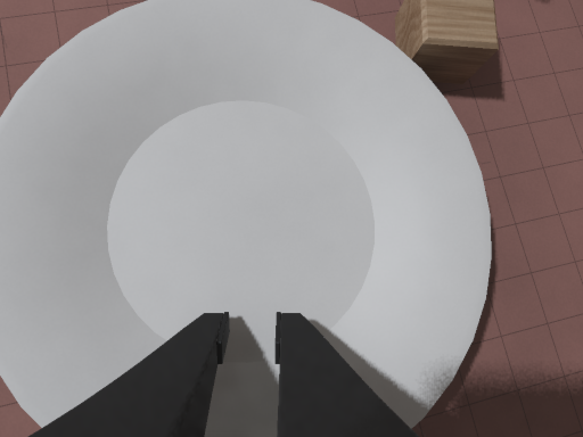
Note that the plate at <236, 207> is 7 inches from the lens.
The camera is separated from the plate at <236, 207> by 7 inches.
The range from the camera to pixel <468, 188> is 7 inches.
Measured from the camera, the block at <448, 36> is 7 inches away.
